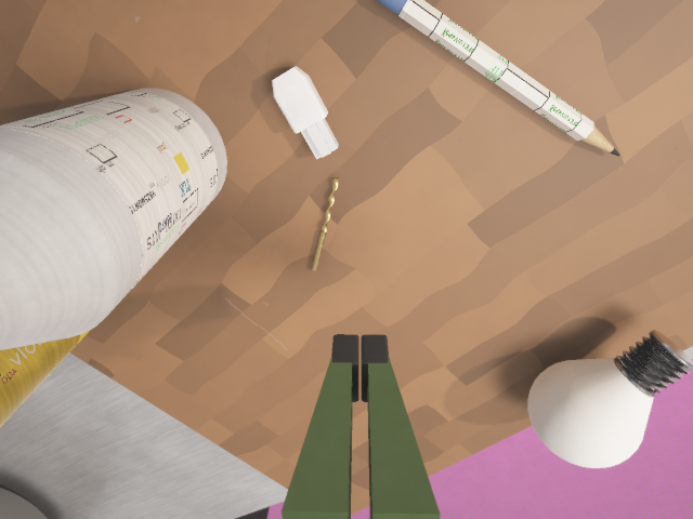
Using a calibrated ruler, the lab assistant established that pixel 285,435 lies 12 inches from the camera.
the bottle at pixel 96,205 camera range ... 4.4 inches.
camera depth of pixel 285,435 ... 12 inches.
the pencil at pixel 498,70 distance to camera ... 6.7 inches.
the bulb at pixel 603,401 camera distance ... 8.3 inches.
